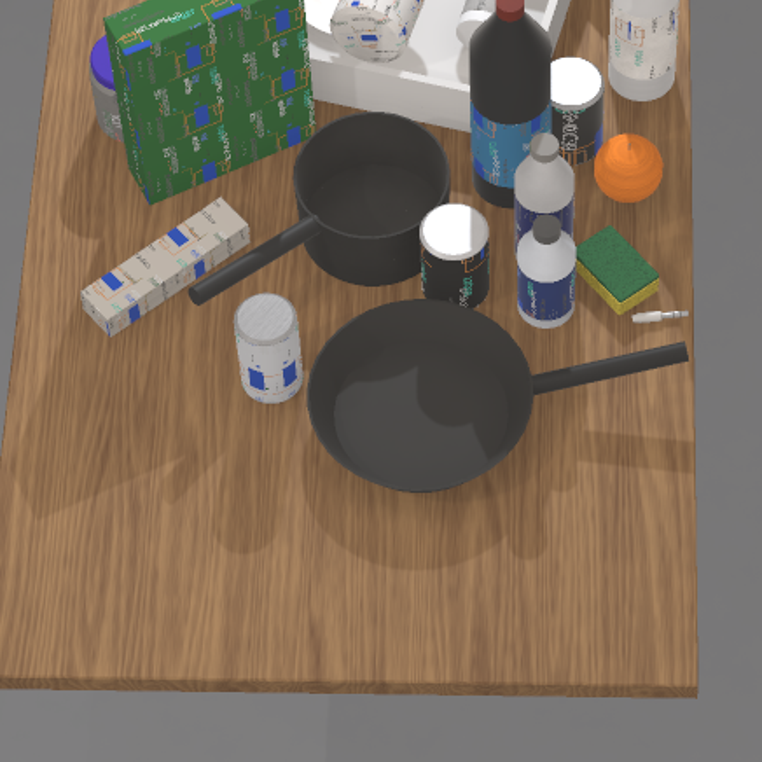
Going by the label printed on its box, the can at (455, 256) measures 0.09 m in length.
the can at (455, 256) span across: 0.06 m
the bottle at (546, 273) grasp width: 0.05 m
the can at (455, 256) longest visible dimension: 0.09 m
